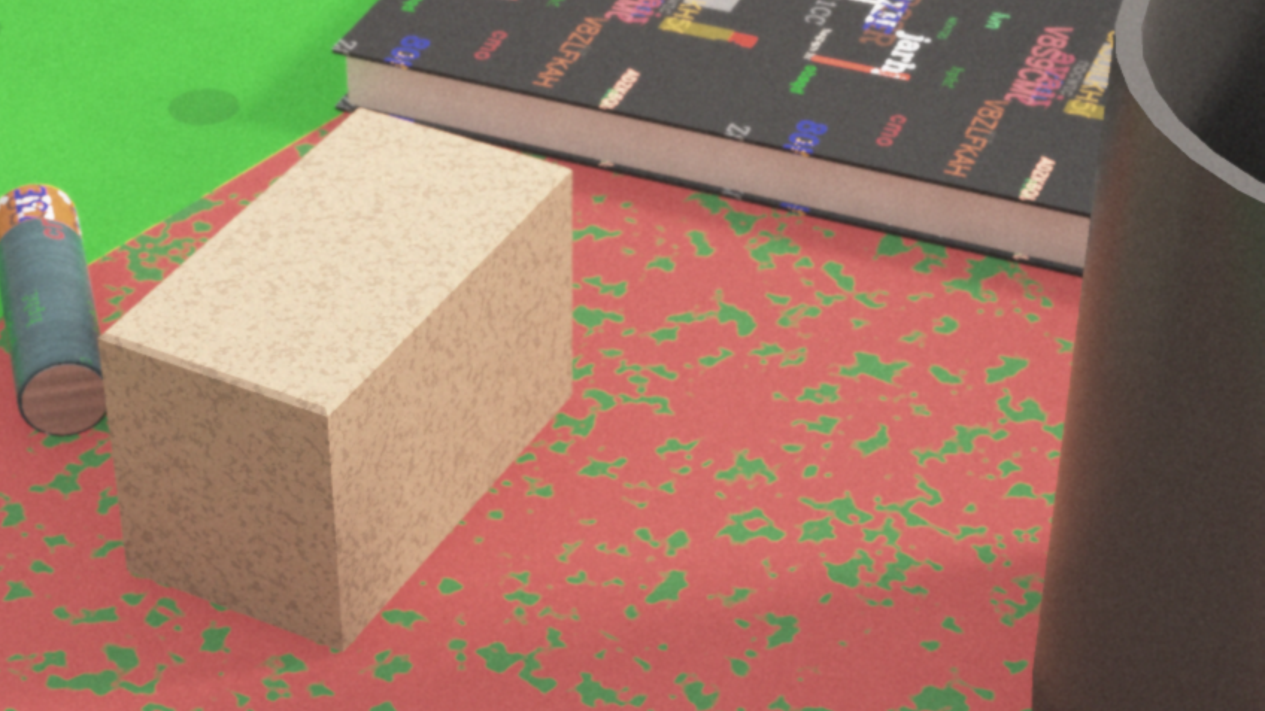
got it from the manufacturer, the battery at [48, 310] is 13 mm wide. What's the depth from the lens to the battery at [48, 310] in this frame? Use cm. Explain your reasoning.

True span ≈ 1.3 cm (your figure)
Opposite edges: (3, 317), (94, 303)
Span in the image = √((94 − 3)² + (317 − 303)²) = 92 px
Focal length ≈ 2900 px
Depth = focal length × true span / span in the image = 2900 × 1.3 / 92 = 41.0 cm
